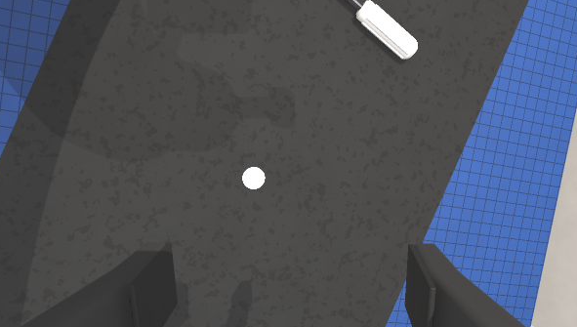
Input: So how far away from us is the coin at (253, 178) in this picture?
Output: roughly 389 millimeters
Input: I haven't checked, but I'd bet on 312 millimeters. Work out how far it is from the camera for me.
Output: roughly 389 millimeters
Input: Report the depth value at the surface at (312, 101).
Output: roughly 393 millimeters
